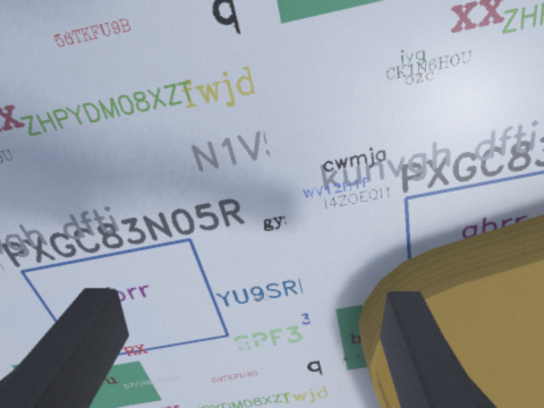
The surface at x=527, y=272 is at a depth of 14.8 cm.
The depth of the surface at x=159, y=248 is 15 cm.
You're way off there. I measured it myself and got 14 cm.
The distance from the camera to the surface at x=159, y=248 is 14 cm.
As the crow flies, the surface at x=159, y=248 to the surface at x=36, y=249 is 4.8 cm.
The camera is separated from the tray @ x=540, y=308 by 14.6 cm.
